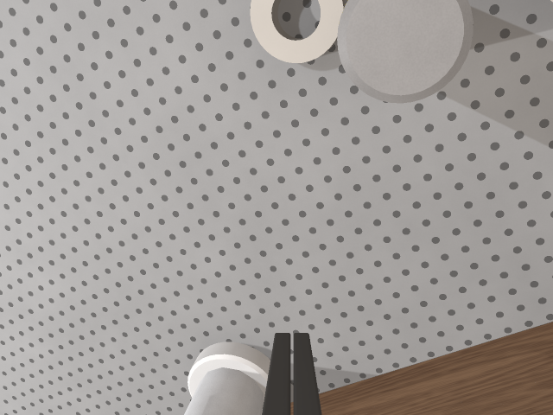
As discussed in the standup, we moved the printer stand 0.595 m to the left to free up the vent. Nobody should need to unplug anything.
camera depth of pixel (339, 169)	0.348 m
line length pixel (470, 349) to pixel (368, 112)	1.197 m
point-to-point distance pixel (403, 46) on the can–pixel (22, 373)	0.541 m
